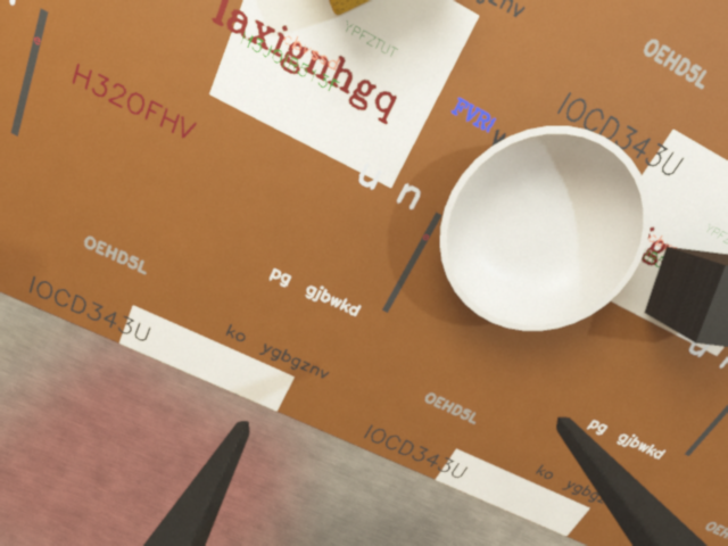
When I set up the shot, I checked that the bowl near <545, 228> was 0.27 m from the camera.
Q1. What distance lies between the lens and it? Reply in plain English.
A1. No need to estimate: it's 0.27 m.

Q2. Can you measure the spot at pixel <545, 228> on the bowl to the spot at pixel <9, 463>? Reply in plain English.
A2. Straight line: 1.985 m.

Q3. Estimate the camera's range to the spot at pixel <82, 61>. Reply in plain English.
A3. 0.251 m.

